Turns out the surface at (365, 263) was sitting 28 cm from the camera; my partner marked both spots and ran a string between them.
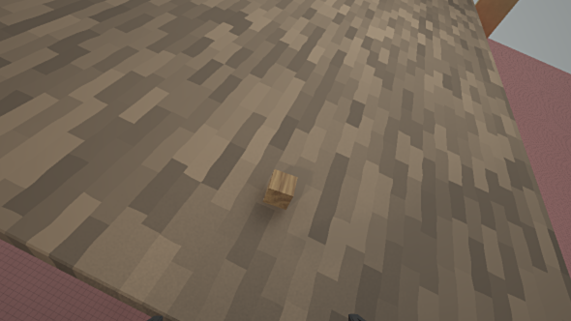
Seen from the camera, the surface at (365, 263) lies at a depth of 28 cm.
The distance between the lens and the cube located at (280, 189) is 27.6 cm.
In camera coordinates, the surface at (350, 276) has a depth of 26.8 cm.
